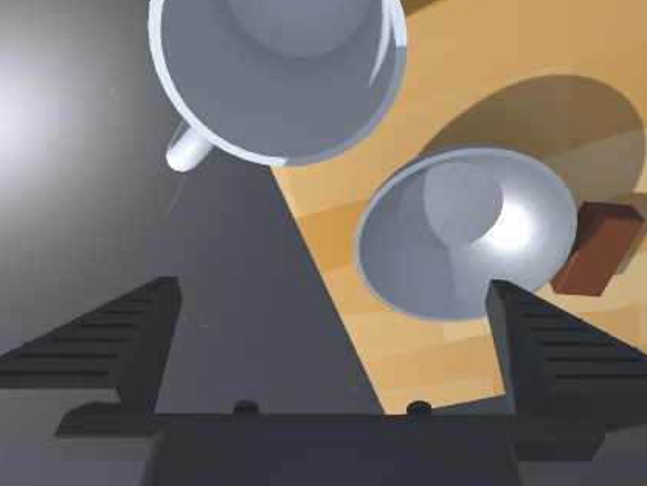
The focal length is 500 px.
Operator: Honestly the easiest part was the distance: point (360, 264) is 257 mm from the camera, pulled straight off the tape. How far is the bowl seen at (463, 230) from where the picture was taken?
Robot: 285 mm.
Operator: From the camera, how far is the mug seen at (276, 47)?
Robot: 223 mm.
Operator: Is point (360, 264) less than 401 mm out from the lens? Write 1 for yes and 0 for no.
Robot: 1
